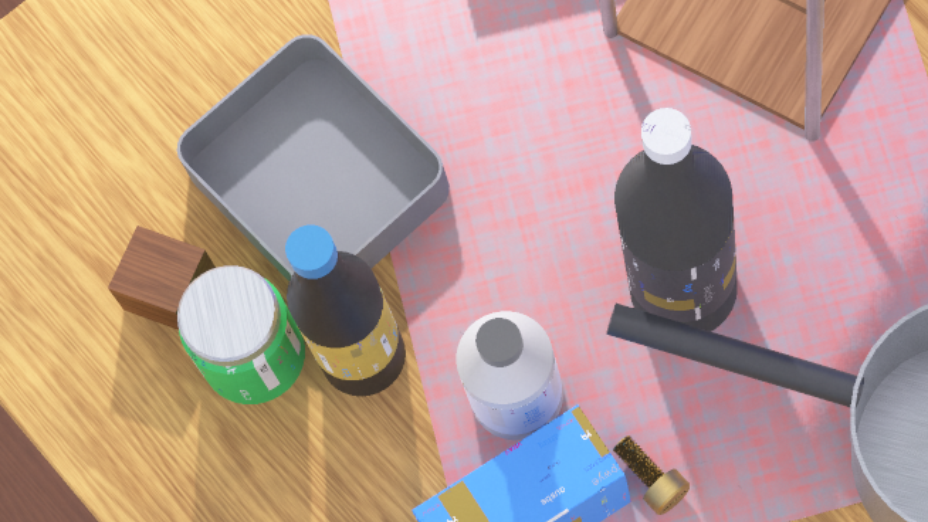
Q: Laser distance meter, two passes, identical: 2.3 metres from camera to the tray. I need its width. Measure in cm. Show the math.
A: Distance from the camera ≈ 230.0 cm (your figure)
Endpoints: (236, 87), (392, 247)
Size in pixels = √((392 - 236)² + (247 - 87)²) = 223 px
Focal length ≈ 2770 px
Actual size = distance from the camera · size in pixels / focal length = 230.0 · 223 / 2770 = 18.5 cm
